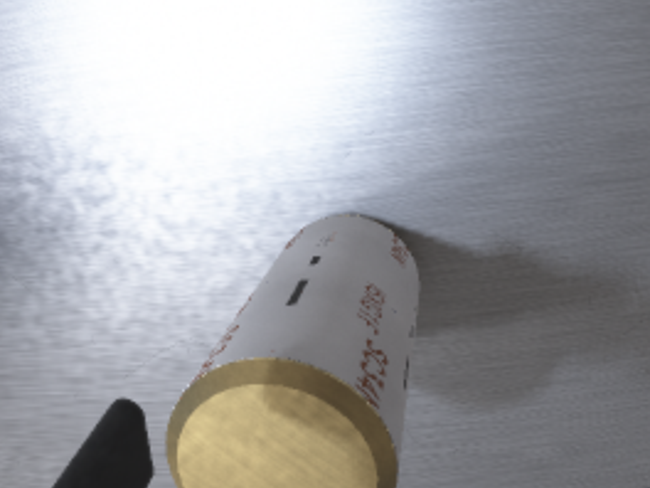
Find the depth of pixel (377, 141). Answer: I'd say 11.2 inches.
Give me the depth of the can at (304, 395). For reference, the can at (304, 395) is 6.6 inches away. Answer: It's 6.6 inches, as stated.
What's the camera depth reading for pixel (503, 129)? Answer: Depth: 10.9 inches.
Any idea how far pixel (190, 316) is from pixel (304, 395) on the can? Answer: It comes to 6.2 inches.
